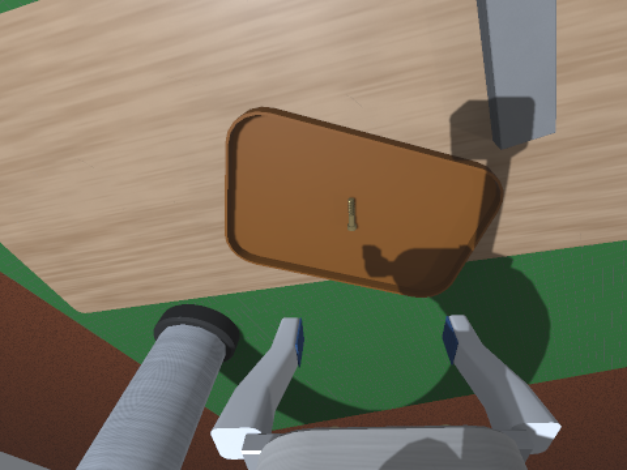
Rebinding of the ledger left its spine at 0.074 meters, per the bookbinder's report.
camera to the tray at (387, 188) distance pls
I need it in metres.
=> 0.234 metres
